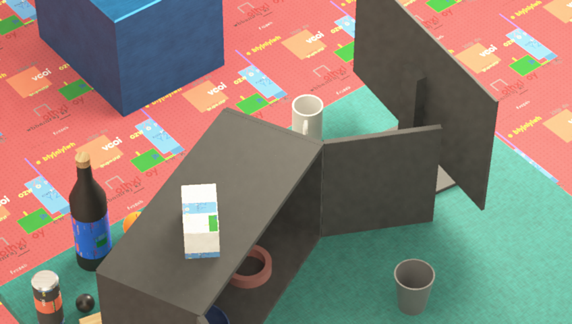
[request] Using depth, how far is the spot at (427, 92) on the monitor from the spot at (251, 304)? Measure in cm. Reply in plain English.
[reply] From the spot at (427, 92) on the monitor to the spot at (251, 304) it is 58 cm.
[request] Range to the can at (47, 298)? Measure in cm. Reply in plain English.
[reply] The distance between the lens and the can at (47, 298) is 315 cm.
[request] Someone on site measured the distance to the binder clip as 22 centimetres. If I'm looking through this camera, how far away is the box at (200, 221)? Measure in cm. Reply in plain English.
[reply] The depth of the box at (200, 221) is 296 cm.
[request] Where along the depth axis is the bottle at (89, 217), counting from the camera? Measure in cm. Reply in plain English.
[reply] Measured from the camera, the bottle at (89, 217) is 322 cm away.
